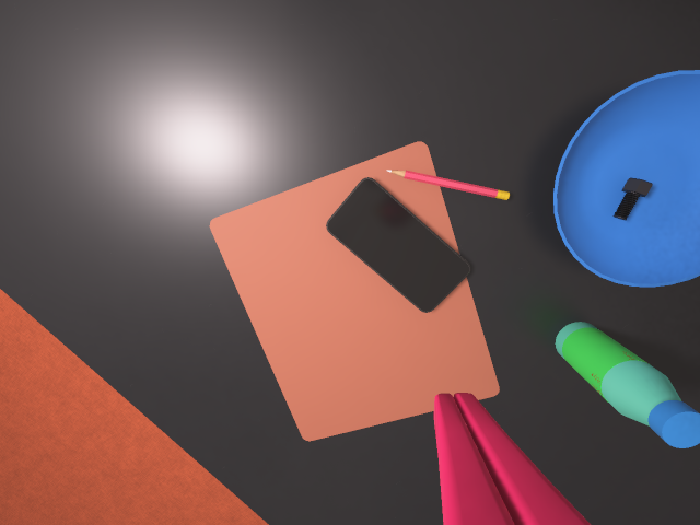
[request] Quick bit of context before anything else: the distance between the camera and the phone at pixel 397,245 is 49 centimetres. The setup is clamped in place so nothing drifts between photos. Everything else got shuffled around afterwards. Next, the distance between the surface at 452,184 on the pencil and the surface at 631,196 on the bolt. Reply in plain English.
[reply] Straight line: 22 centimetres.
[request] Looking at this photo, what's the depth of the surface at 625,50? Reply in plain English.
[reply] It's 42 centimetres away.
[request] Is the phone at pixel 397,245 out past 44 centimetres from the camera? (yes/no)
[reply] yes
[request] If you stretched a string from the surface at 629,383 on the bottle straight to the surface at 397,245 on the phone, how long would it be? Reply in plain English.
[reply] 31 centimetres
